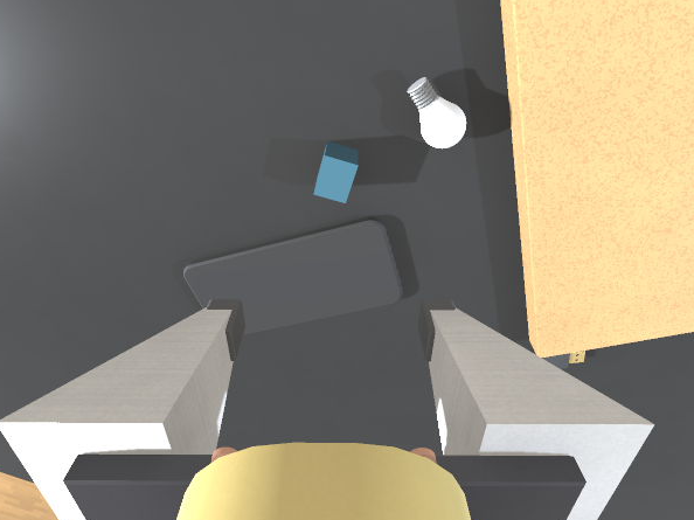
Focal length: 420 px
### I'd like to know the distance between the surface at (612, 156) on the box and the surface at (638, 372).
21 cm

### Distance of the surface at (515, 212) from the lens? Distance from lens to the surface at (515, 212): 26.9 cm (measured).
26.9 cm

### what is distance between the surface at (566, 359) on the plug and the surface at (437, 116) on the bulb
22.3 cm

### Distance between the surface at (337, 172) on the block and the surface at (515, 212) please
12 cm

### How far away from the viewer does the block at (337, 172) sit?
23.1 cm

